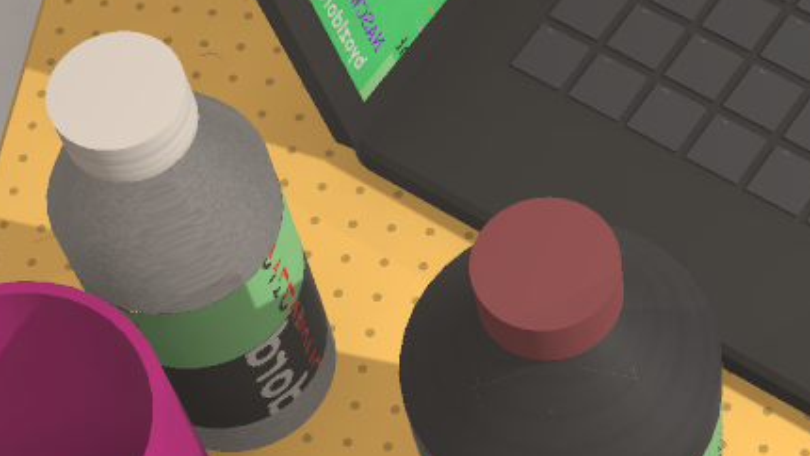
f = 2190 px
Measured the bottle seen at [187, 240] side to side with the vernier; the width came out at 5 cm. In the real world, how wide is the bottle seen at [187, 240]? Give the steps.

Real size = 5.0 cm (as stated)
So the width is 5.0 cm.
